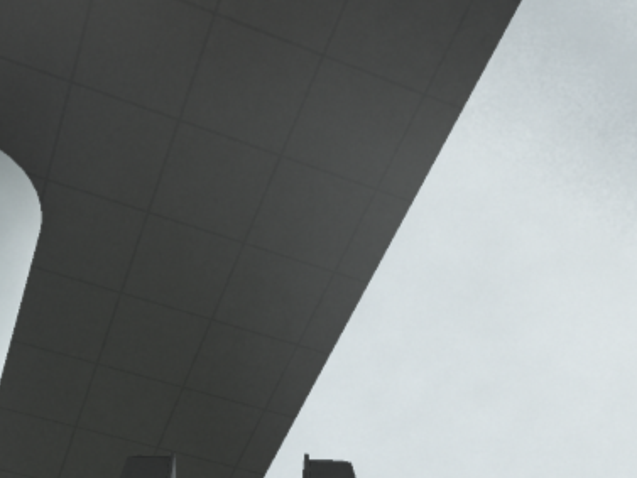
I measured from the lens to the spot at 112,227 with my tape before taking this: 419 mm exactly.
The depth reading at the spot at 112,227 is 419 mm.
